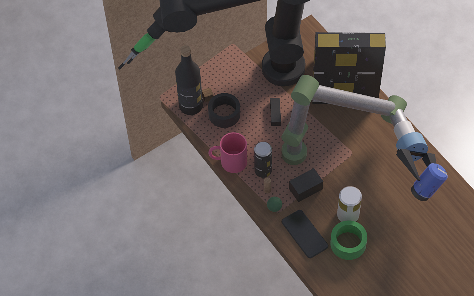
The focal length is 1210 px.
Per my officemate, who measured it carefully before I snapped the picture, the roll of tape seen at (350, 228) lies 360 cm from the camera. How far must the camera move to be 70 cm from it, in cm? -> 290 cm
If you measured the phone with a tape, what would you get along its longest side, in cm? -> 15 cm
